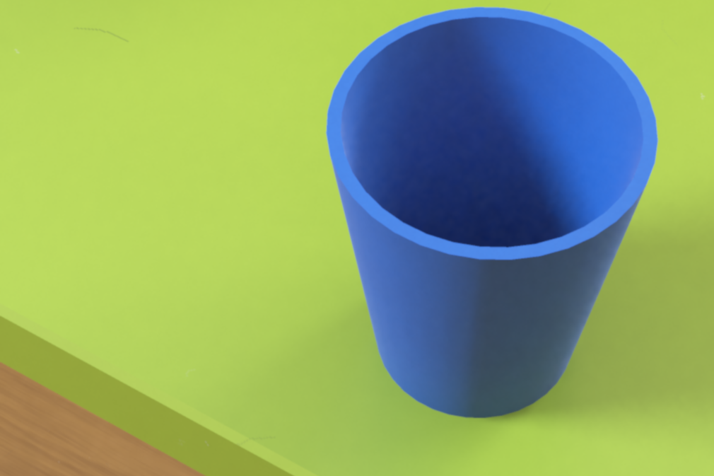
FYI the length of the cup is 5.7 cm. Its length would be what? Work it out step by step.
Actual size ≈ 5.7 cm (your figure)
No estimate is needed, so the answer is 5.7 cm.
